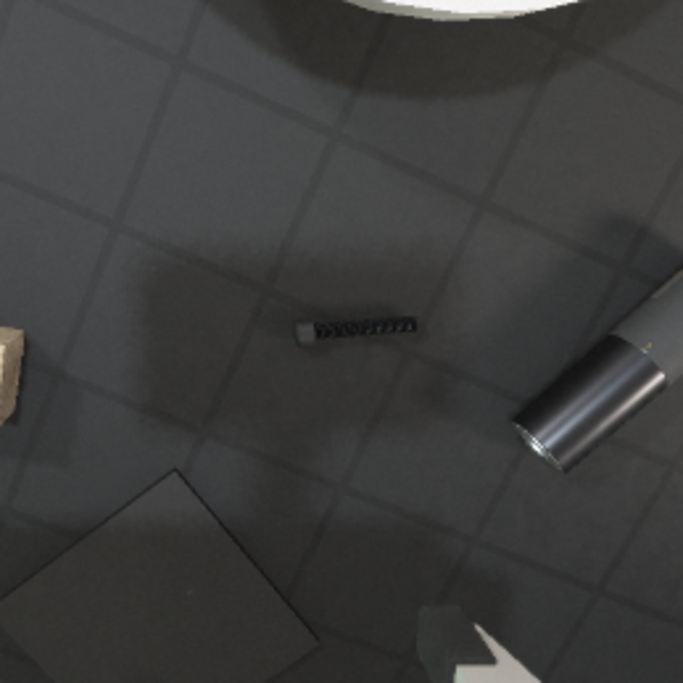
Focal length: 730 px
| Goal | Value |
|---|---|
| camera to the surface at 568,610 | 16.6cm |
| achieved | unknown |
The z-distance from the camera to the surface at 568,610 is 24.9cm.
